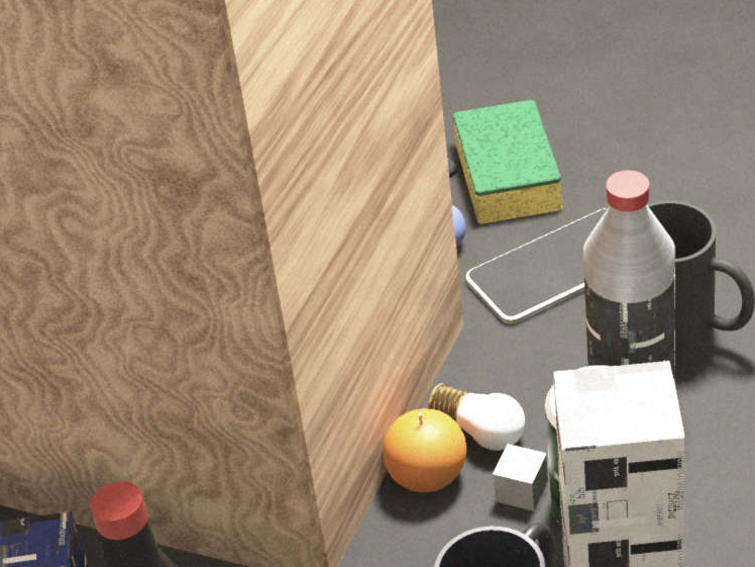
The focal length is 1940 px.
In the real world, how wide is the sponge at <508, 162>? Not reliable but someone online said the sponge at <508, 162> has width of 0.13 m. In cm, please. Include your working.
Depth ≈ 165.5 cm
Edge pixels: (463, 169), (553, 153)
Size in the image = √((553 − 463)² + (169 − 153)²) = 91 px
Actual size = depth × size in the image ÷ focal length = 165.5 × 91 ÷ 1940 = 7.8 cm
